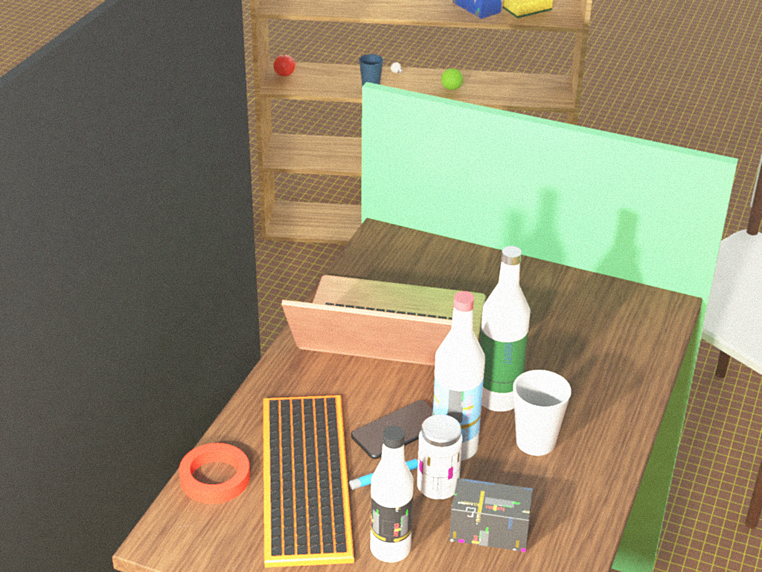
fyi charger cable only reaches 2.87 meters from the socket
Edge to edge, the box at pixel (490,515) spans 0.11 meters.
